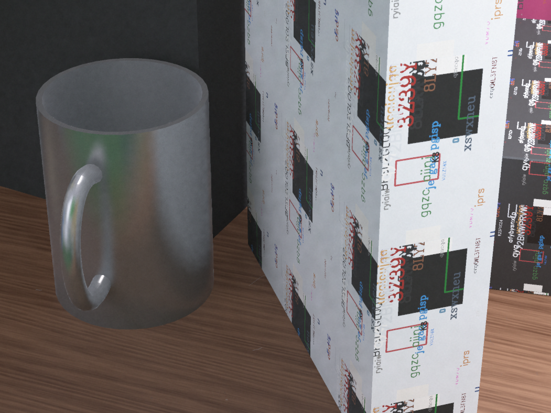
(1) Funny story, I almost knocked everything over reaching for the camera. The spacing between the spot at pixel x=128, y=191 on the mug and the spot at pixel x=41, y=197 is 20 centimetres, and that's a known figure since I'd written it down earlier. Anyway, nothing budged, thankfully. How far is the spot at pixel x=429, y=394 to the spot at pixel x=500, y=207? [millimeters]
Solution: I get 162mm.
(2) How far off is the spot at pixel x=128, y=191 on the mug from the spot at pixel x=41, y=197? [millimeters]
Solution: Straight line: 200mm.
